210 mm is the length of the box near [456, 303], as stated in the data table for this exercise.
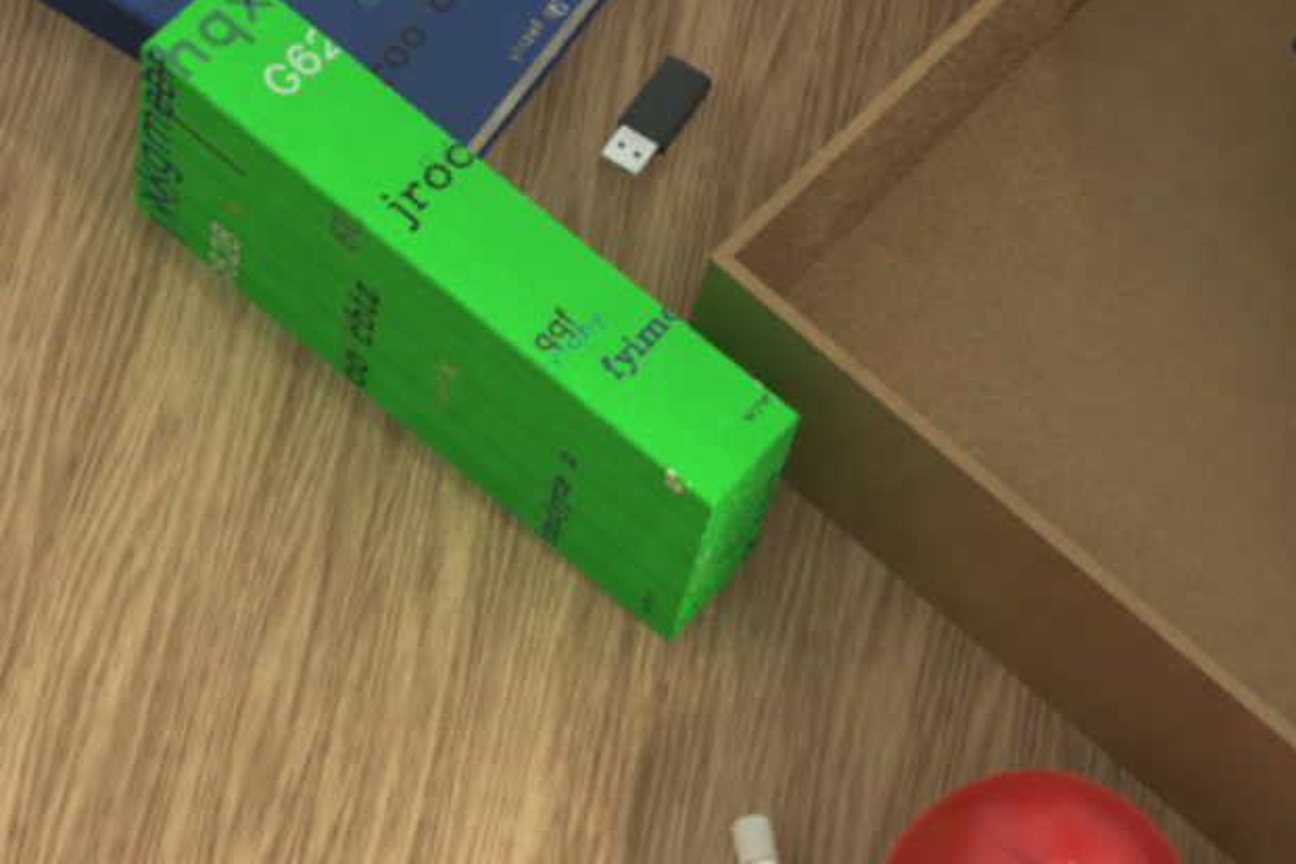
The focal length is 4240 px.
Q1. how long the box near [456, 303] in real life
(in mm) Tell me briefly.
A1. 210 mm.

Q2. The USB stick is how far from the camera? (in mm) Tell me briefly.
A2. It's 1227 mm away.

